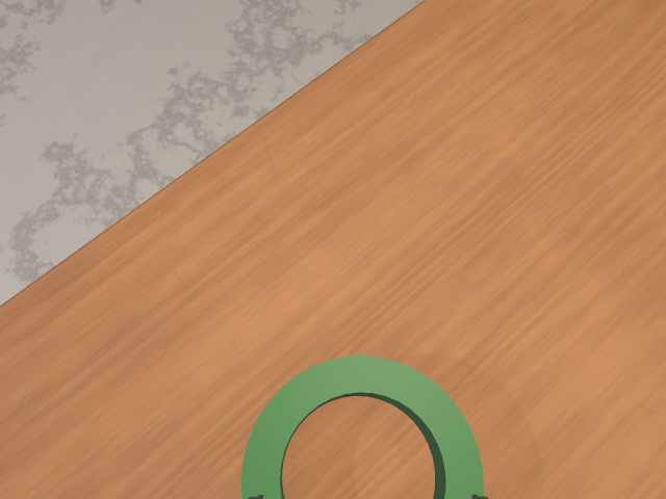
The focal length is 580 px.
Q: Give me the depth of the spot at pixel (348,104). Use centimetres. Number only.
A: 35.5
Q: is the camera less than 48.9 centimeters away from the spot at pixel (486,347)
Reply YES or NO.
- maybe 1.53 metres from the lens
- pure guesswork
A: YES.
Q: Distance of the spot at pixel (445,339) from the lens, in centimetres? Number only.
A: 31.2
